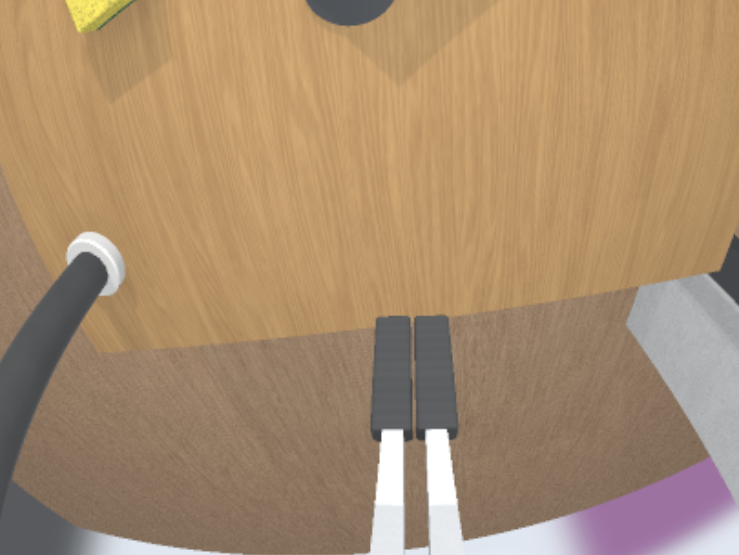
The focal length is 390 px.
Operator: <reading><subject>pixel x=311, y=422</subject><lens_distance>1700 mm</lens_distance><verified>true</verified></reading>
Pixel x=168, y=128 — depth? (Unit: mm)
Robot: Approximately 347 mm.
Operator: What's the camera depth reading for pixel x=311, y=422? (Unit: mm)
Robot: 1700 mm.
